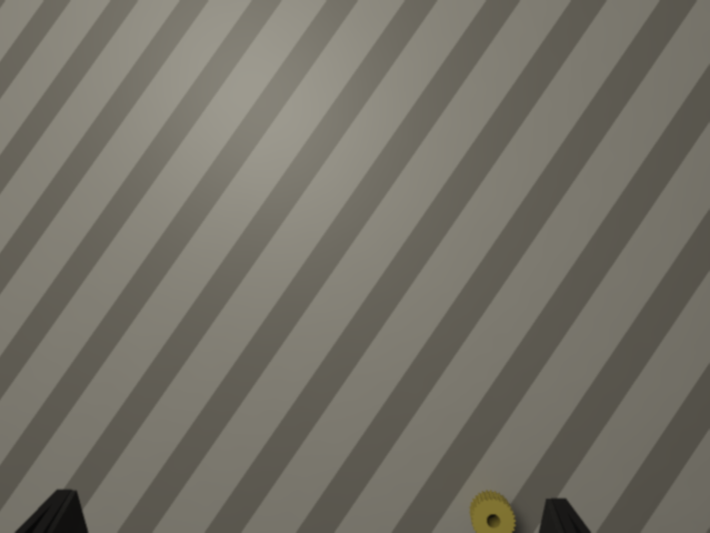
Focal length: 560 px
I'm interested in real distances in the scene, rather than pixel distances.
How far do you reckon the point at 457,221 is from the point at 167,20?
about 28.9 cm
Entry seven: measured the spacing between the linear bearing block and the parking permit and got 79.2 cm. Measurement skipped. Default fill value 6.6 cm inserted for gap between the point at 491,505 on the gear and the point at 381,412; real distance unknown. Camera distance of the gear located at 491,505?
about 36.2 cm
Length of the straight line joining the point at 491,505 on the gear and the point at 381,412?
about 9.3 cm
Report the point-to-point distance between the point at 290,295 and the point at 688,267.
about 27.8 cm
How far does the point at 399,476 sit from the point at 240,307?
about 16.8 cm
